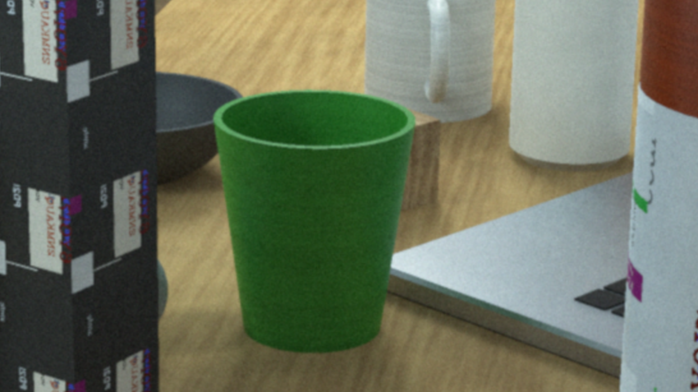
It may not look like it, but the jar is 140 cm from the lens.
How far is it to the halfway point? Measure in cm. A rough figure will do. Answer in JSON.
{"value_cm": 70}

